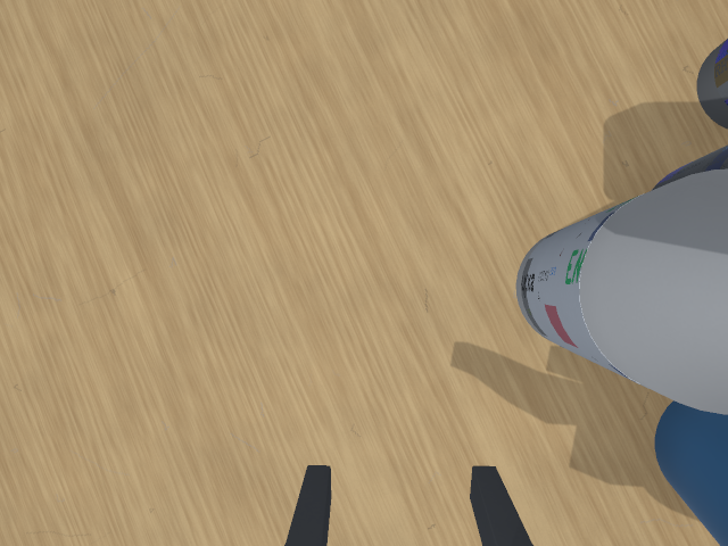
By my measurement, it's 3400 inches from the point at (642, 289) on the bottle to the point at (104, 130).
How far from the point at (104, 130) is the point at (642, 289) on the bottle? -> I think there's been a mix-up: it looks like 10.9 inches, not 3400 inches.
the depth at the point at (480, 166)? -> 9.8 inches
